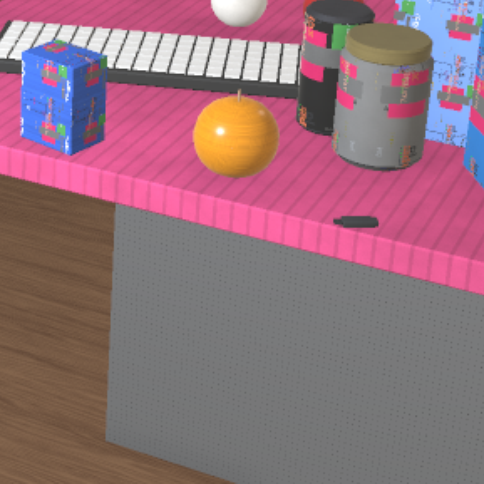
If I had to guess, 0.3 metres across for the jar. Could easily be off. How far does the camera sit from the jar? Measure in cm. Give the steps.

Actual span ≈ 8.2 cm
Edge pixels: (336, 92), (428, 101)
Span in pixels = √((428 − 336)² + (101 − 92)²) = 92 px
Focal length ≈ 1500 px
Depth = focal length × actual span ÷ span in pixels = 1500 × 8.2 ÷ 92 = 133.7 cm
